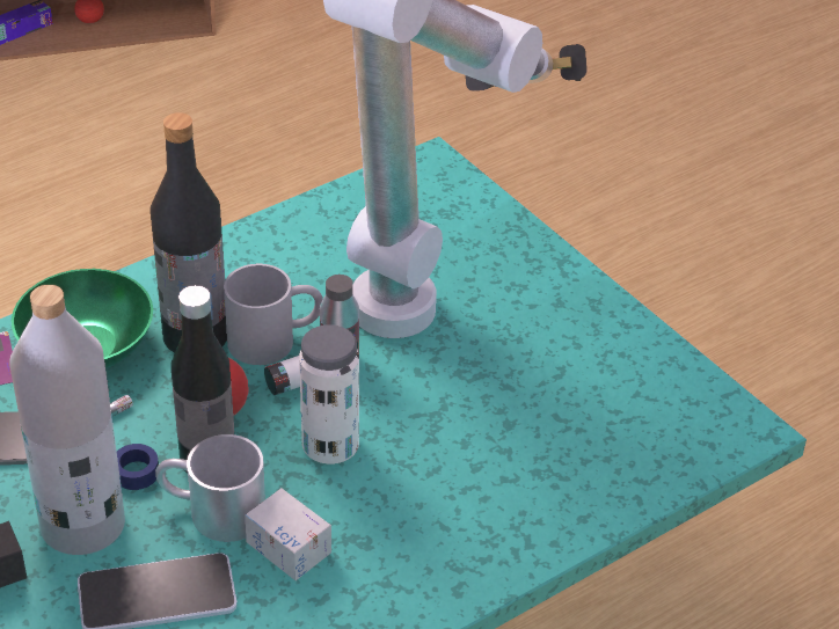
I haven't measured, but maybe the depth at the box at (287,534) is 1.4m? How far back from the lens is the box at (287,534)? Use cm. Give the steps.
Real size: about 8.4 cm
Edge pixels: (255, 507), (321, 559)
Size in pixels = sqrt((321 - 255)^2 + (559 - 507)^2) = 84 px
Focal length: about 1720 px
Distance = focal length * real size / size in pixels = 1720 * 8.4 / 84 = 172.0 cm
